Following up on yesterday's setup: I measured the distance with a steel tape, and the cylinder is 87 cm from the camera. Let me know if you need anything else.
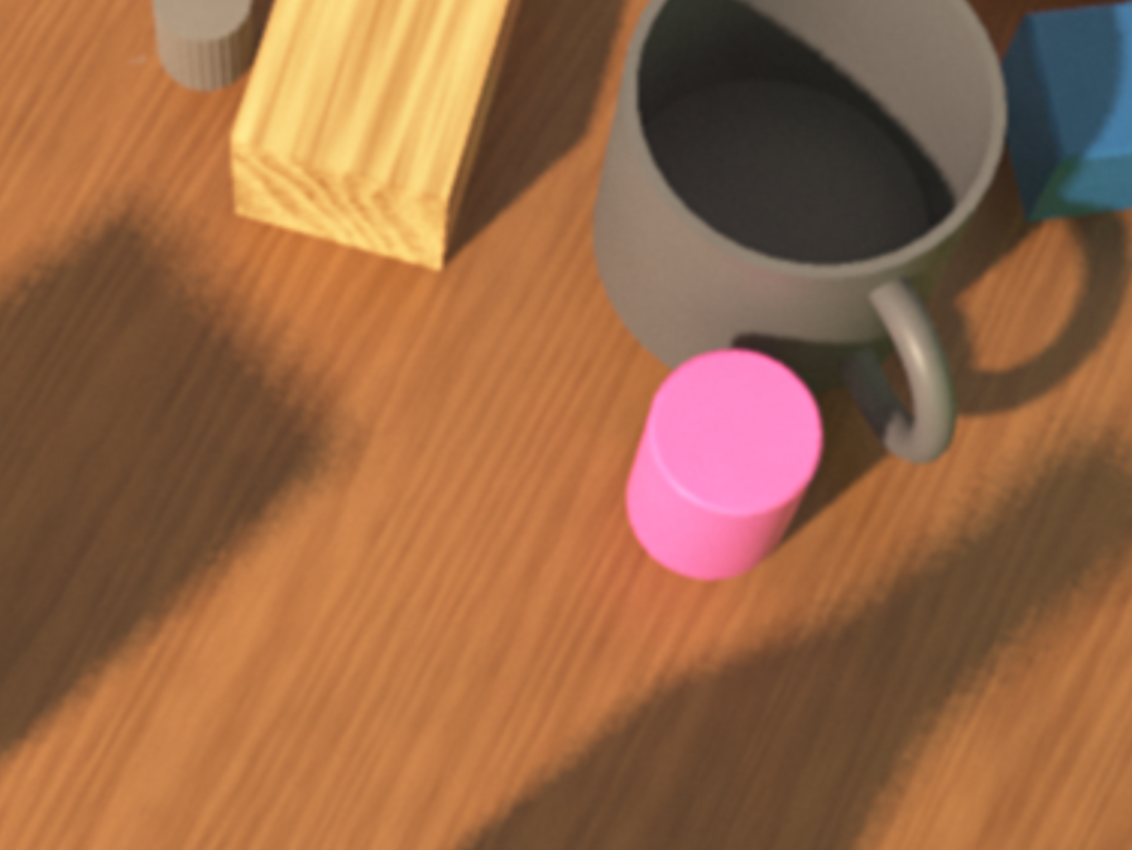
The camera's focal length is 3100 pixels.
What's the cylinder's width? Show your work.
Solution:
Depth ≈ 87.0 cm (from the question)
Endpoints: (648, 427), (798, 502)
Apparent size = √((798 − 648)² + (502 − 427)²) = 168 px
Physical size = depth × apparent size ÷ focal length = 87.0 × 168 ÷ 3100 = 4.7 cm
